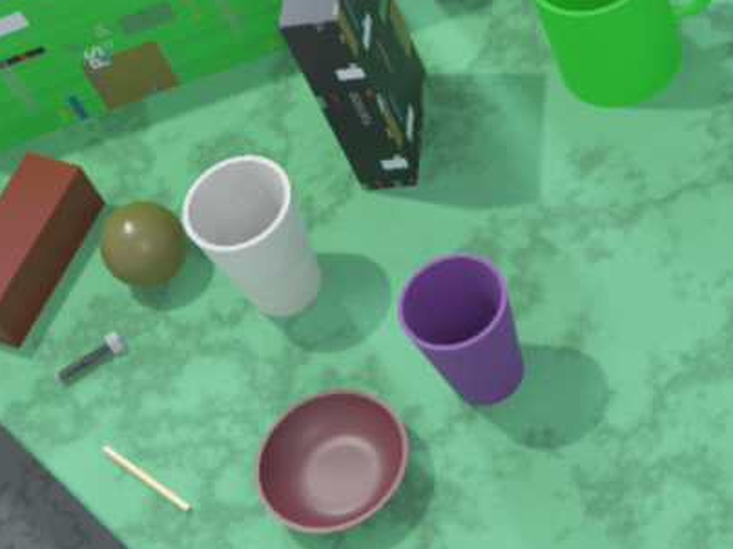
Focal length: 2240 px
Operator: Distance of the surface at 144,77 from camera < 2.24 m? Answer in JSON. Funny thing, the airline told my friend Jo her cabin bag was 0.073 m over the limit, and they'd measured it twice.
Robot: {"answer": true}
